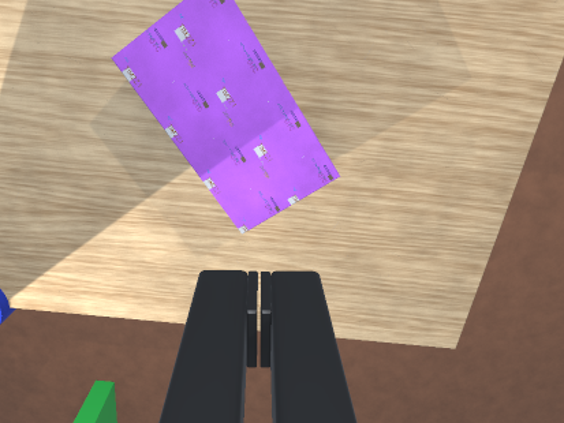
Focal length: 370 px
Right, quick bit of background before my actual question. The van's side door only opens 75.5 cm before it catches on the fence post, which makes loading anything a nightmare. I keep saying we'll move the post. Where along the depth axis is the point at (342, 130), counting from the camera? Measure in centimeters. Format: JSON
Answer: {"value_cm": 43.2}
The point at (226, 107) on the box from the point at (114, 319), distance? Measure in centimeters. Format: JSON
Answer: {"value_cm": 144.6}
